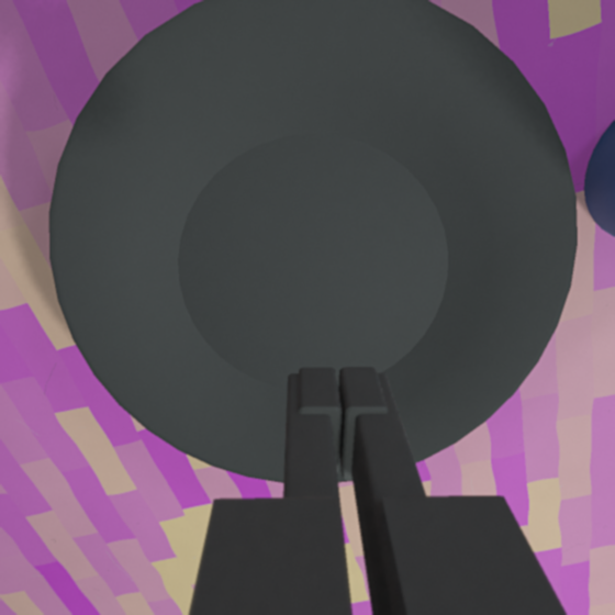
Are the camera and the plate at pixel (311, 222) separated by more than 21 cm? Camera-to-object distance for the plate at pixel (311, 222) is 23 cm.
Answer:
Yes.
